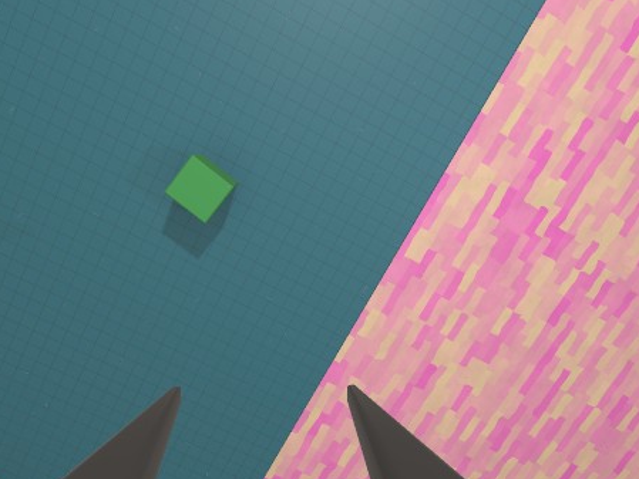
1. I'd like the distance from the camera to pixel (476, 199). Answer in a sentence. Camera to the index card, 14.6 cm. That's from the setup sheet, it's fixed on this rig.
The distance between the lens and pixel (476, 199) is 113.4 cm.
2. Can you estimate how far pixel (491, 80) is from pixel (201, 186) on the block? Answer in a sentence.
The direct distance between pixel (201, 186) on the block and pixel (491, 80) works out to 27.4 cm.
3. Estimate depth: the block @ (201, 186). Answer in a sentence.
The camera is separated from the block @ (201, 186) by 34 cm.
